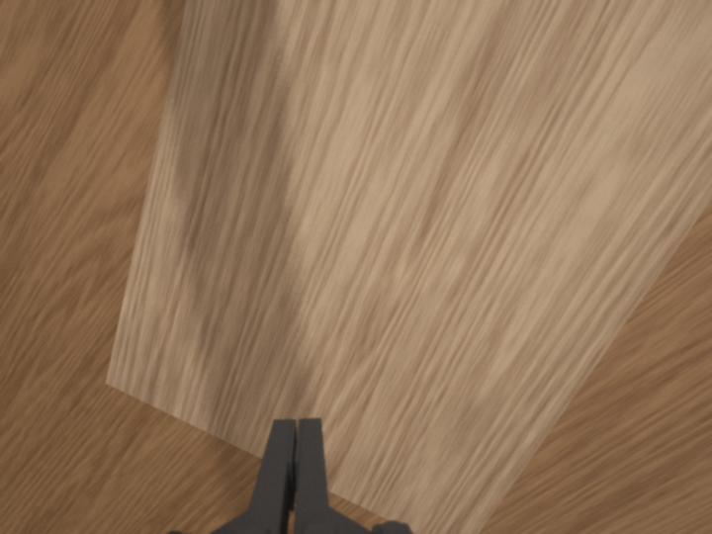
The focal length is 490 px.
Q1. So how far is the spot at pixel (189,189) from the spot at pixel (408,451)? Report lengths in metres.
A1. Approx. 0.19 m

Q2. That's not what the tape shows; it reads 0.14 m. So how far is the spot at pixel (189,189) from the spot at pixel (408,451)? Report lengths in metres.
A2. 0.14 m

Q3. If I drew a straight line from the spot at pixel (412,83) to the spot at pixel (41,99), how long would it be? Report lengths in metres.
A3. Approx. 0.14 m

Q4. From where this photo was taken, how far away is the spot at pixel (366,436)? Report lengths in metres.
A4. Approx. 0.21 m

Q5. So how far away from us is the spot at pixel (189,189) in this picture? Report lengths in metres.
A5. Approx. 0.19 m

